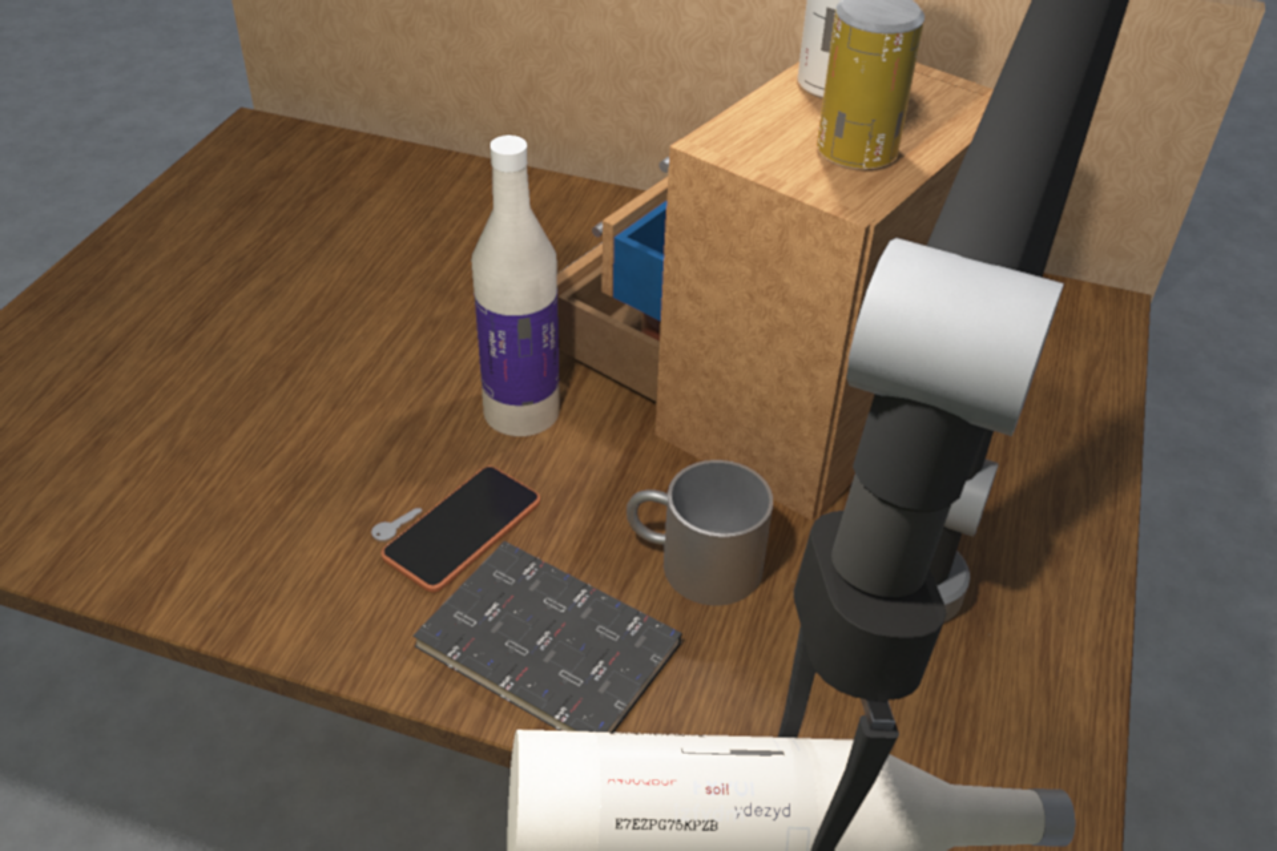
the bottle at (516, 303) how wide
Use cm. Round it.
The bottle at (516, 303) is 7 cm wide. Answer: 7 cm
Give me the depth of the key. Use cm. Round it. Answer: roughly 105 cm
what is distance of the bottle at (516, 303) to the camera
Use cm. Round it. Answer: roughly 104 cm
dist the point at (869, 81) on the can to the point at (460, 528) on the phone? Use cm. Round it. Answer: roughly 49 cm
